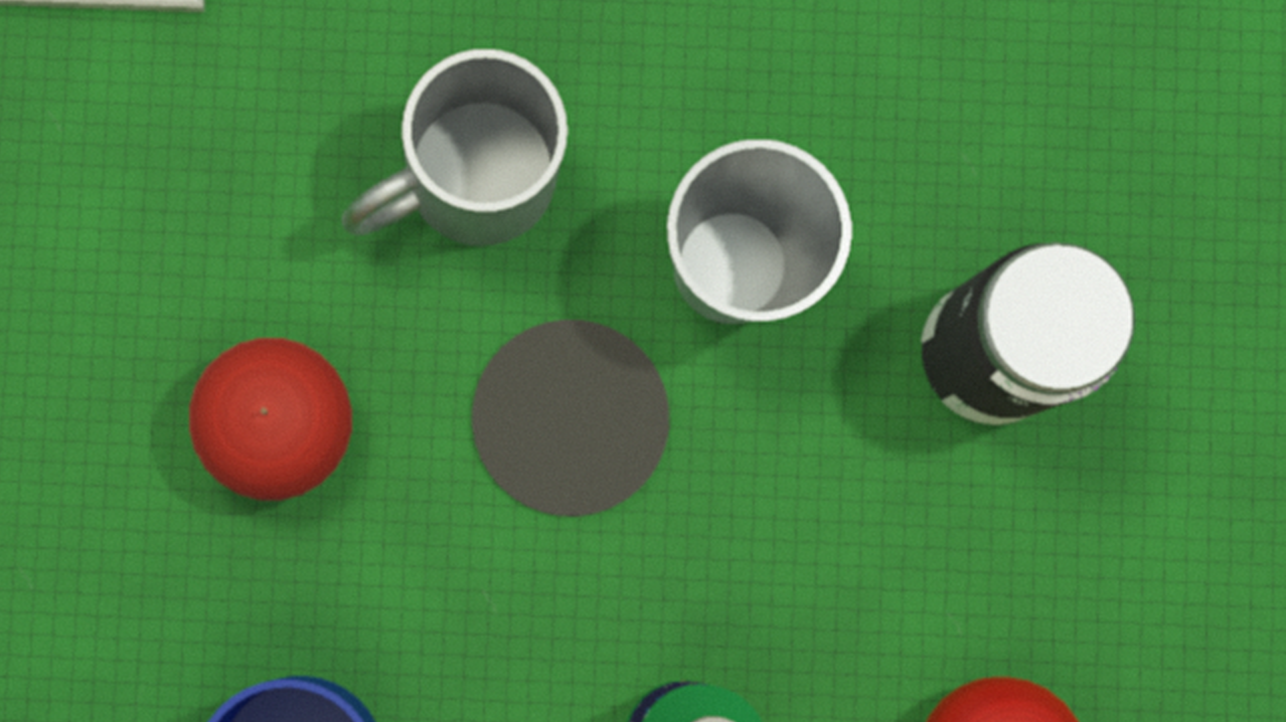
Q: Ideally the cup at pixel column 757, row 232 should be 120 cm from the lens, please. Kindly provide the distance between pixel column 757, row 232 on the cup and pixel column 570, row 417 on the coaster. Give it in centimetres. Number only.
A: 12.3
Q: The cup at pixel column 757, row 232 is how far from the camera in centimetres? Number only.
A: 117.5
